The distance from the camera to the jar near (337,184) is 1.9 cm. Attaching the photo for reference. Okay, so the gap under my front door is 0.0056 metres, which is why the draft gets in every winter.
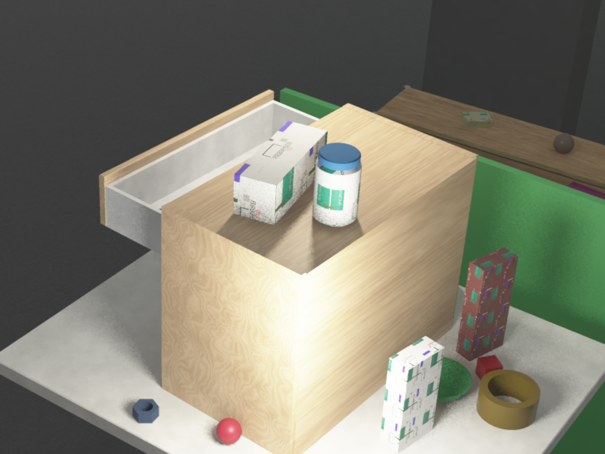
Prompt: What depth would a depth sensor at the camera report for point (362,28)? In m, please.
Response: 5.76 metres

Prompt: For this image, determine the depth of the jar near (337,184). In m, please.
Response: About 1.9 metres, going by the photo. Is 1.9 cm a typo?

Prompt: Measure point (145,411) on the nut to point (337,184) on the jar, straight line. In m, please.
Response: 0.52 metres

